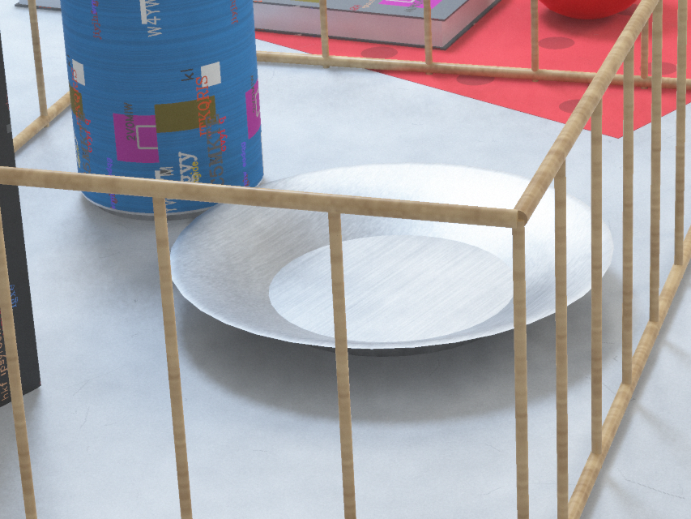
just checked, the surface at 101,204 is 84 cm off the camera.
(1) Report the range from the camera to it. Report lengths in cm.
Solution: 84 cm
